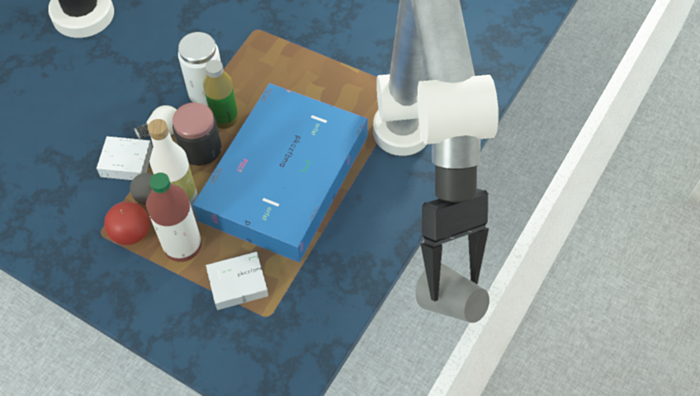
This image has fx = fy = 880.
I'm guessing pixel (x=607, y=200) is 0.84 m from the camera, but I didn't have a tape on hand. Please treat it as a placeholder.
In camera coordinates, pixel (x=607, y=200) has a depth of 2.39 m.
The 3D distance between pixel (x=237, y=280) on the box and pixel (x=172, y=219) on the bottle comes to 0.16 m.
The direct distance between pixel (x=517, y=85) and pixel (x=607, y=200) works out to 0.81 m.
